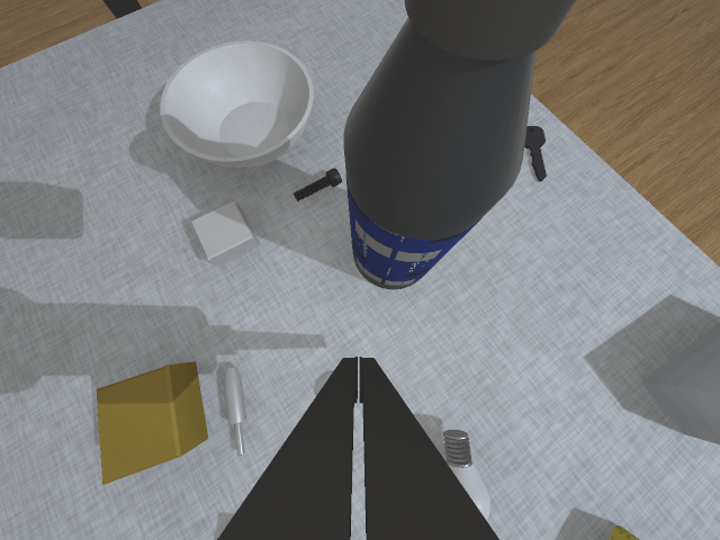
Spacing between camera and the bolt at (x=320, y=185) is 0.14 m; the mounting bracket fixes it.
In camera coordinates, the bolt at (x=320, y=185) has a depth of 0.14 m.
